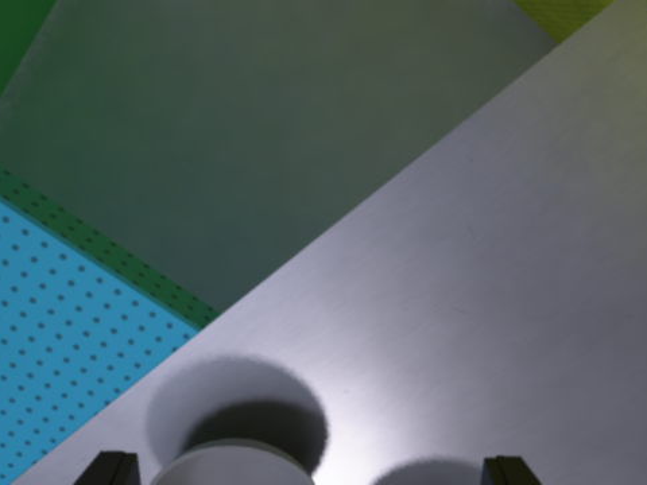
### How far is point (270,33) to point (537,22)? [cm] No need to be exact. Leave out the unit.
42

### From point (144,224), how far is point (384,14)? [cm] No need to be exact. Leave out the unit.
55

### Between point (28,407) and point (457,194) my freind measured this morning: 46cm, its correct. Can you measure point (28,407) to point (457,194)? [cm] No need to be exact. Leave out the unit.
46

